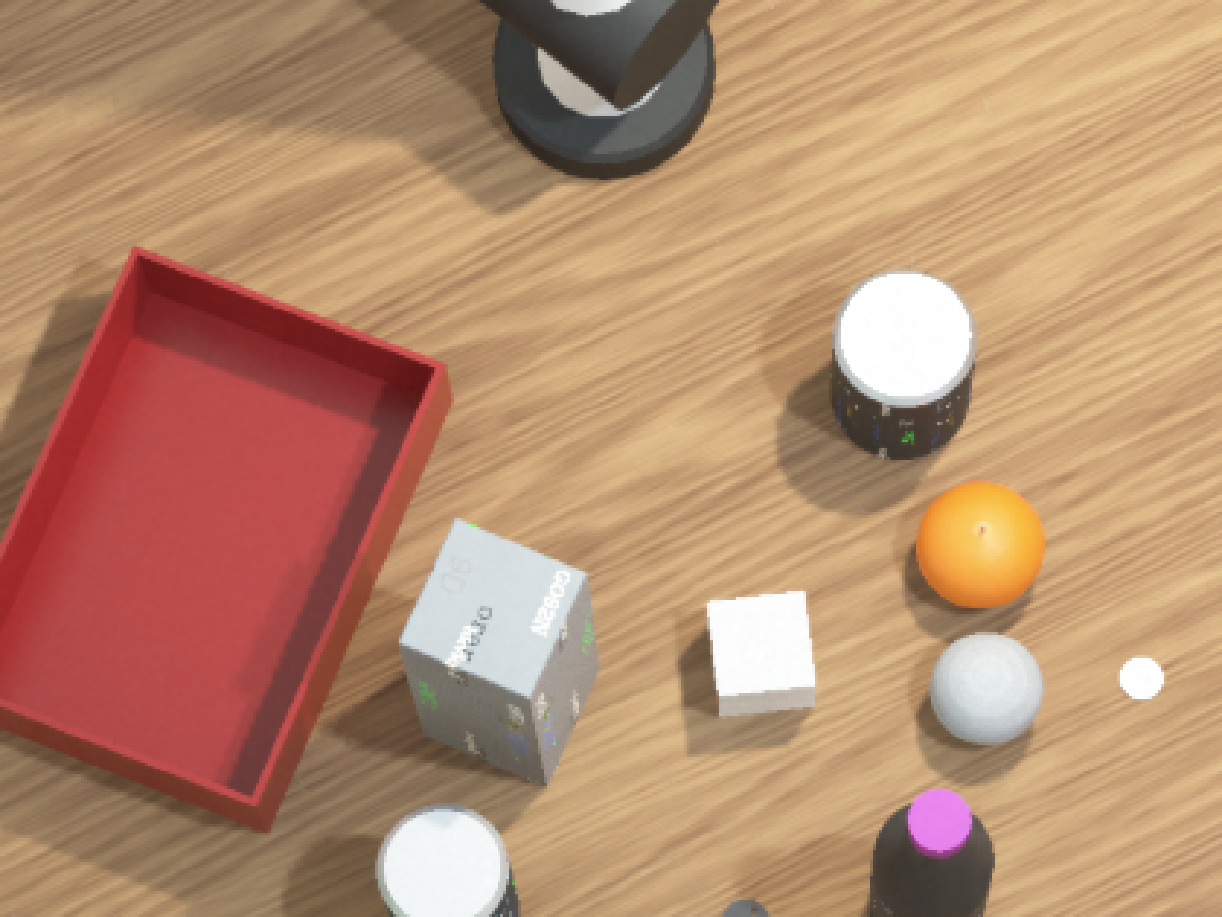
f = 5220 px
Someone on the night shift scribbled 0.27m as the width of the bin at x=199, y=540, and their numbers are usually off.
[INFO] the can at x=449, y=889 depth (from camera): 2.59m.
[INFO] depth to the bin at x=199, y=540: 2.77m.
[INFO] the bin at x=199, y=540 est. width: 0.19m.
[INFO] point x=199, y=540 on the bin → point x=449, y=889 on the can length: 0.28m.
